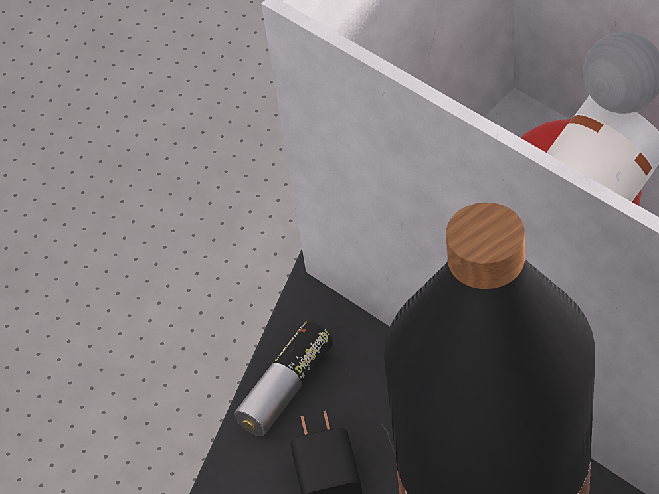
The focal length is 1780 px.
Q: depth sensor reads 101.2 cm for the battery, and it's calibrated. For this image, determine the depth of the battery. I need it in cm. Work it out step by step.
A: Distance from the camera ≈ 101.2 cm (as stated)
So the depth is 101.2 cm.
